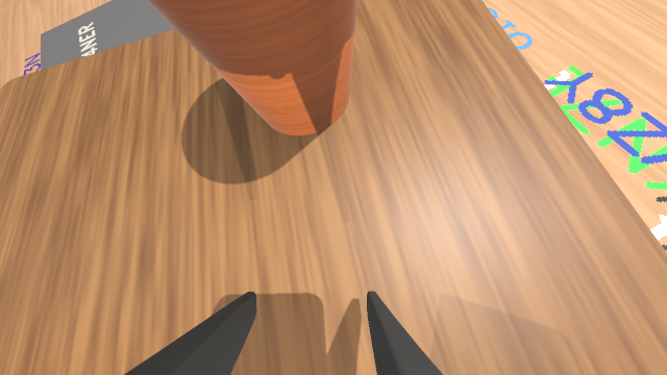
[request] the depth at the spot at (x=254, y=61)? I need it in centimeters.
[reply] Its depth is about 7.8 cm.
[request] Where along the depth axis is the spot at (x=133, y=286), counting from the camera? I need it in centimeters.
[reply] Maybe 11.6 cm.
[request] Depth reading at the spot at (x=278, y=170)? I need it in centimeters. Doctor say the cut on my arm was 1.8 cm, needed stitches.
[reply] I'd say 12.8 cm.
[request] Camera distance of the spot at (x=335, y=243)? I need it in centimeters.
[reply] Roughly 11 cm.
